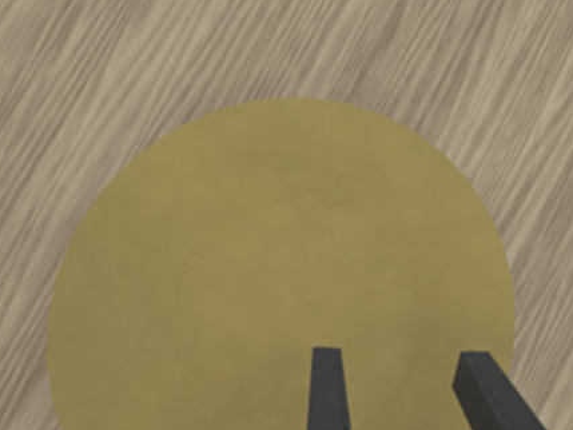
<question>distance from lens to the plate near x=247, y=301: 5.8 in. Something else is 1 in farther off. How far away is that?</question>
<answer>6.8 in.</answer>
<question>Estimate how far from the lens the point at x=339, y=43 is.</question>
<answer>6.3 in.</answer>
